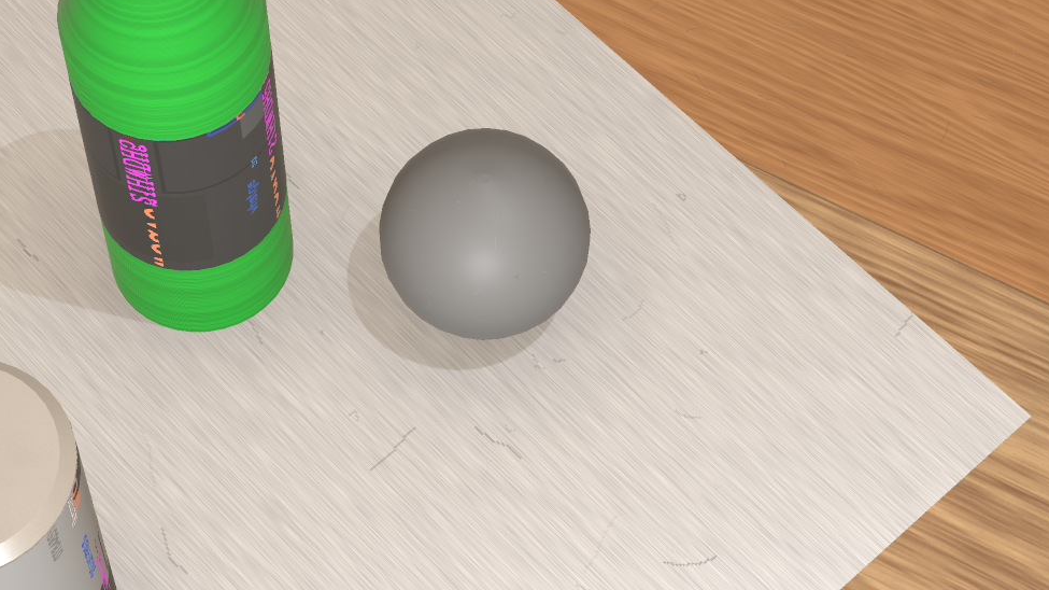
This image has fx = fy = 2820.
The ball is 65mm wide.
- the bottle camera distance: 788mm
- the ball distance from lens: 853mm
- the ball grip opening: 65mm
